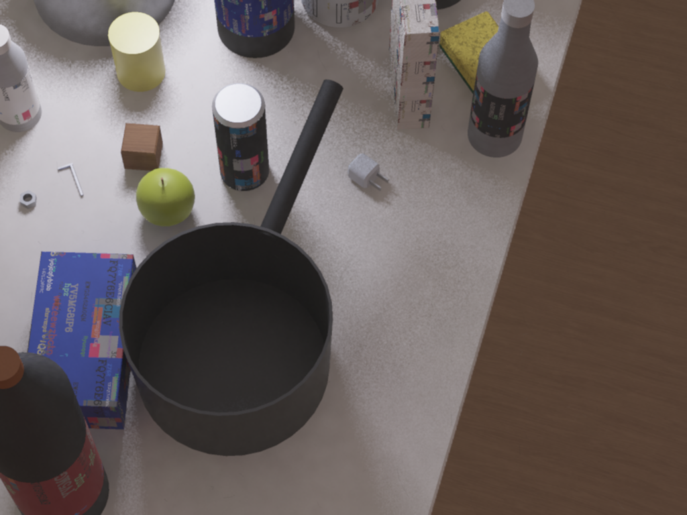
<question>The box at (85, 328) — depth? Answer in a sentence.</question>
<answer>It's roughly 1.46 meters from the lens.</answer>
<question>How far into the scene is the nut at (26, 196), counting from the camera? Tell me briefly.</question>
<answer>1.59 meters, roughly.</answer>
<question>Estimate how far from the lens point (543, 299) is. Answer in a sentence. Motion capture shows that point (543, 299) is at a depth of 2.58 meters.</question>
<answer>It's 2.58 meters.</answer>
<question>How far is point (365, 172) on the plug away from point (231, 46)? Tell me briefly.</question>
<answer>Straight line: 0.23 meters.</answer>
